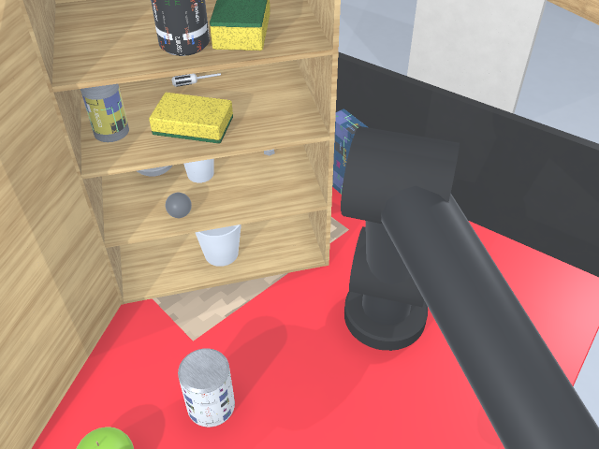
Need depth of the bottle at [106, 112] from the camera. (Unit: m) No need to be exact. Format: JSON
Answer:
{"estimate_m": 0.93}
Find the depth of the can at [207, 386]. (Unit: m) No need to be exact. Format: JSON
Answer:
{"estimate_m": 0.9}
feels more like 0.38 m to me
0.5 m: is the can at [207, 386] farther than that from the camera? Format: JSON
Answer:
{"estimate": true}
